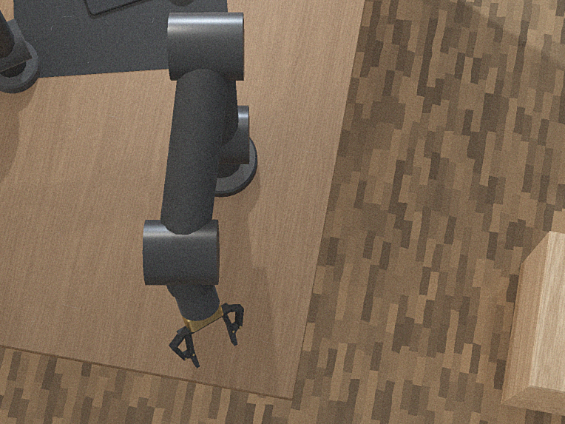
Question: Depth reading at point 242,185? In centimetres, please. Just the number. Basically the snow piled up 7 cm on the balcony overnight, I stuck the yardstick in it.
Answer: 253

